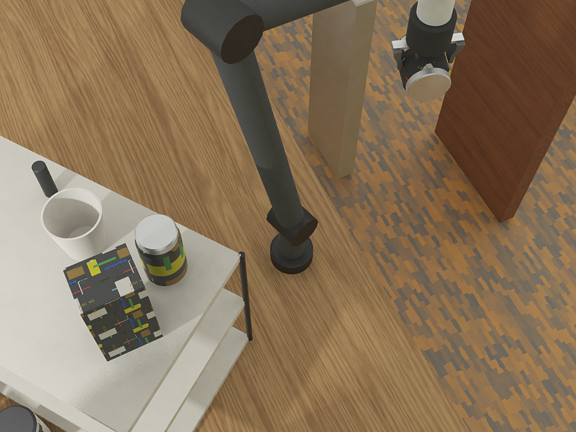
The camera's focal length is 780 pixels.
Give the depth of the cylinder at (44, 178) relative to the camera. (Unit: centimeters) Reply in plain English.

The cylinder at (44, 178) has a depth from the camera of 114.9 cm.

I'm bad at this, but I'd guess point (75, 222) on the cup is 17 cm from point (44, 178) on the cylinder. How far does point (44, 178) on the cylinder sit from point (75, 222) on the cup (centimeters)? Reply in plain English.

The distance from point (75, 222) on the cup to point (44, 178) on the cylinder is 7.8 cm.

